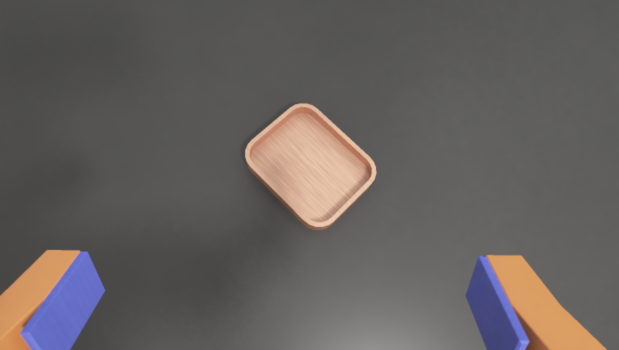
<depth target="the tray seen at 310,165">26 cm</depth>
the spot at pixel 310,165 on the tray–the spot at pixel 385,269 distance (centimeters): 8
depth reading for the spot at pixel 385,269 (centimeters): 24
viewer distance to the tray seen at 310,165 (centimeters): 26
